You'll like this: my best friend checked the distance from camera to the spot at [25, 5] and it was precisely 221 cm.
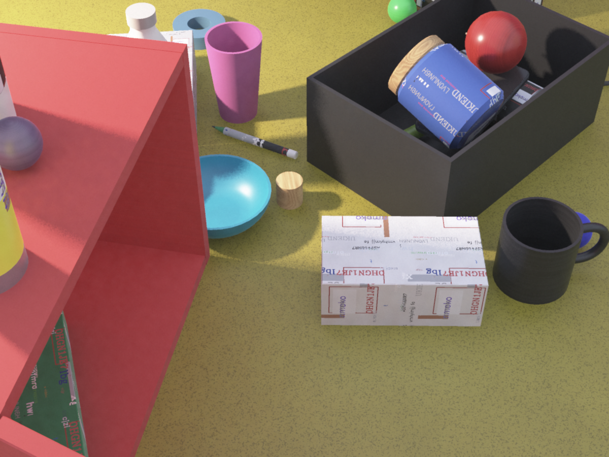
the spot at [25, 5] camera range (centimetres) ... 221
